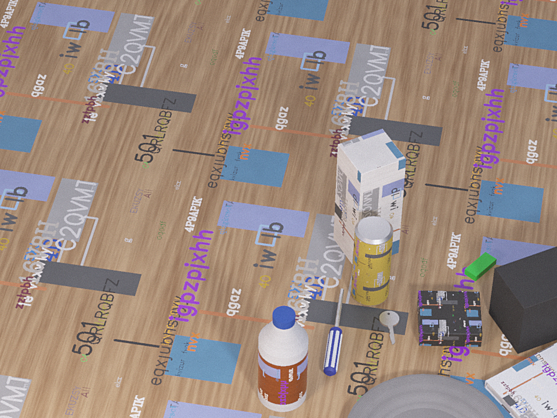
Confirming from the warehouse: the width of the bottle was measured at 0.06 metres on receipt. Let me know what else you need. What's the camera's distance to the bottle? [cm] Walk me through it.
Physical size = 6.0 cm (your figure)
Opposite edges: (258, 358), (306, 359)
Apparent size = sqrt((306 - 258)^2 + (359 - 358)^2) = 48 px
Focal length: about 2110 px
Distance from the camera = focal length * physical size / apparent size = 2110 * 6.0 / 48 = 263.8 cm
